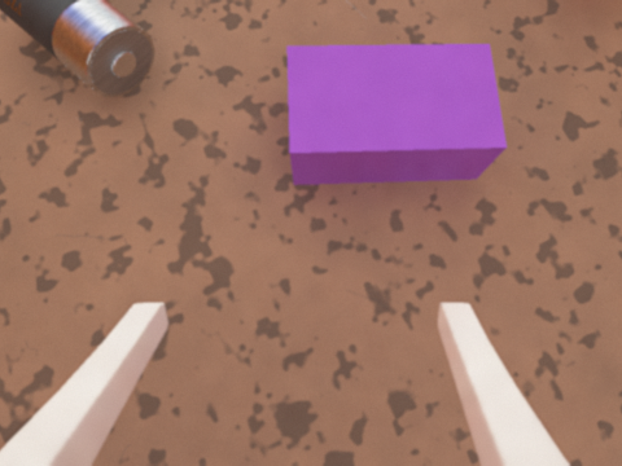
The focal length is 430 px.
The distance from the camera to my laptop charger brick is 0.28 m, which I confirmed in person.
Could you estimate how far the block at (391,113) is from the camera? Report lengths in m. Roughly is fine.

Approx. 0.16 m.

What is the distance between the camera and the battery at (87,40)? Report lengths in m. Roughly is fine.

Approx. 0.17 m.

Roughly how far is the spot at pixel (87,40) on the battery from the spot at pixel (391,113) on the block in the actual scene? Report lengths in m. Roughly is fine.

Approx. 0.12 m.

